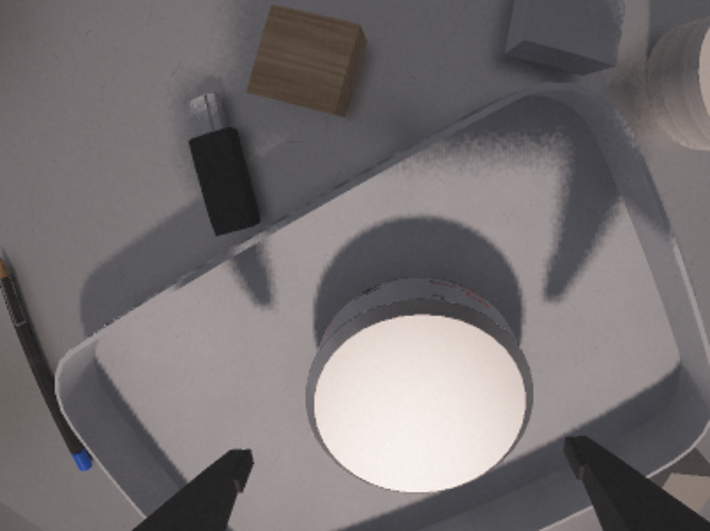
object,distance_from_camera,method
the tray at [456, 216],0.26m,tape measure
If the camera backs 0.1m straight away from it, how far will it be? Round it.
Going by the figure you gave, it's 0.36m.
